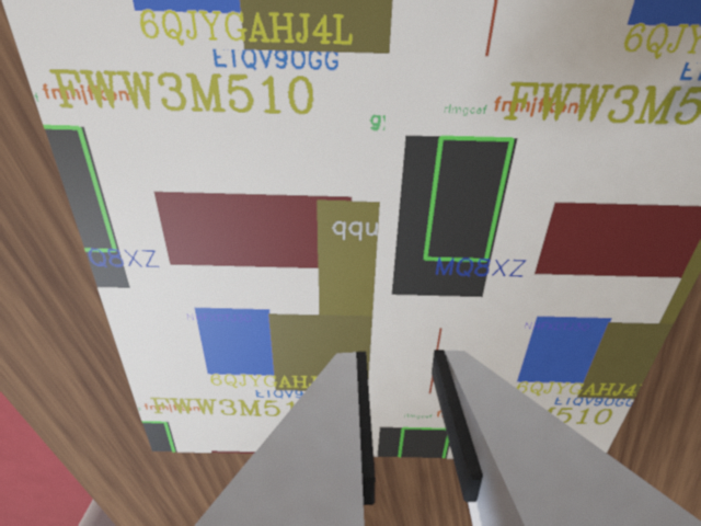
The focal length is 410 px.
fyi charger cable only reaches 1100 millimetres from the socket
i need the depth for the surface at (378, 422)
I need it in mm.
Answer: 179 millimetres
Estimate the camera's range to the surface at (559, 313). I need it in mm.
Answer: 150 millimetres
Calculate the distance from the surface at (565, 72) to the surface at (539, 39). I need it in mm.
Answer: 12 millimetres
